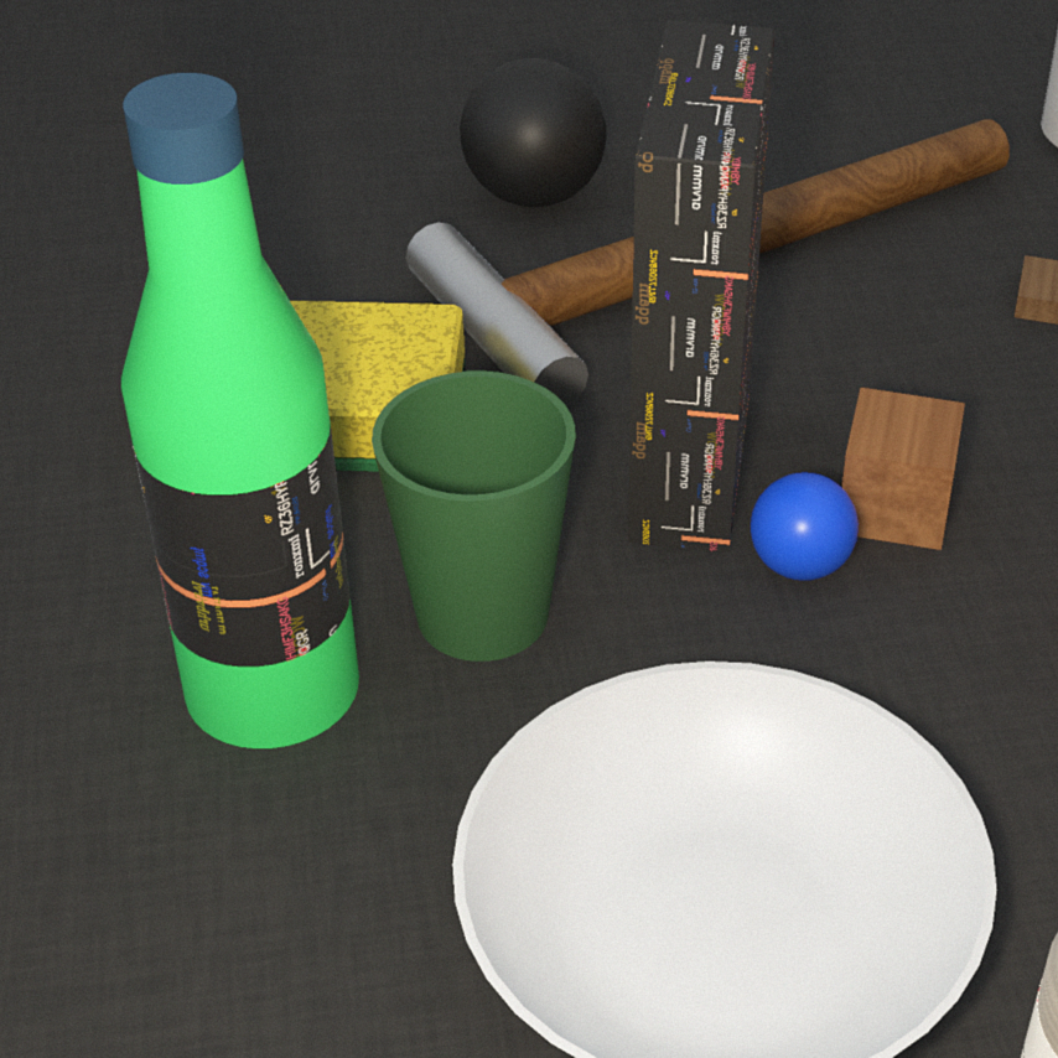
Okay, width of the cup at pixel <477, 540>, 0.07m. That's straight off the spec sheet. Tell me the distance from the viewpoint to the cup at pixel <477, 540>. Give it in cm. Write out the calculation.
Actual size ≈ 7.0 cm (from the question)
Opposite edges: (395, 536), (567, 492)
Size in pixels = √((567 - 395)² + (536 - 492)²) = 178 px
Focal length ≈ 1970 px
Depth = focal length × actual size / size in pixels = 1970 × 7.0 / 178 = 77.5 cm
